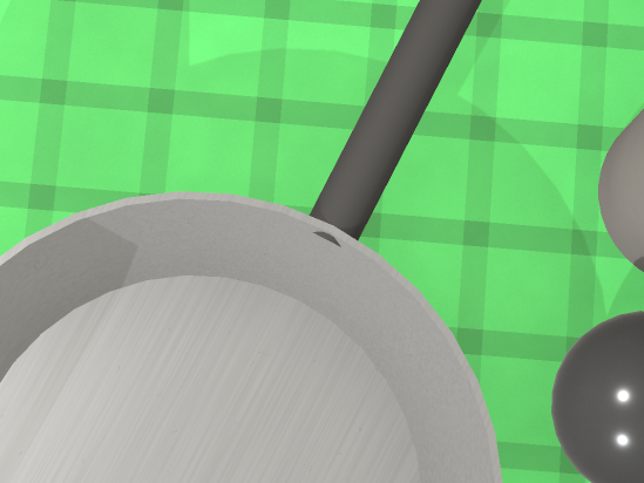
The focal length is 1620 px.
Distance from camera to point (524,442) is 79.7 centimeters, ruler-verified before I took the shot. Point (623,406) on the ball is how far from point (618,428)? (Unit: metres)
~0.01 m
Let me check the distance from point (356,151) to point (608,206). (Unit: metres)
~0.135 m
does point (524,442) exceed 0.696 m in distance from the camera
yes
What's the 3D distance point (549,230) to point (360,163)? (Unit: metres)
~0.117 m
